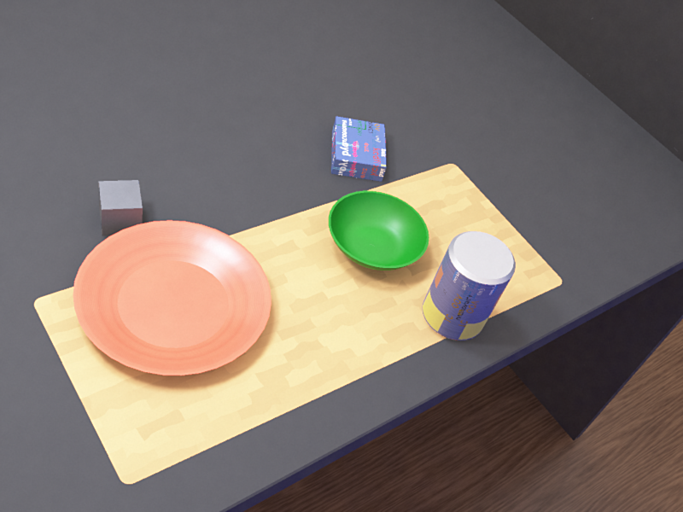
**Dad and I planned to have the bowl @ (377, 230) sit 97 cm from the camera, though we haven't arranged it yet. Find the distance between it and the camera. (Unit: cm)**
approx. 100.4 cm

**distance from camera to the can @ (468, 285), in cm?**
approx. 84.9 cm

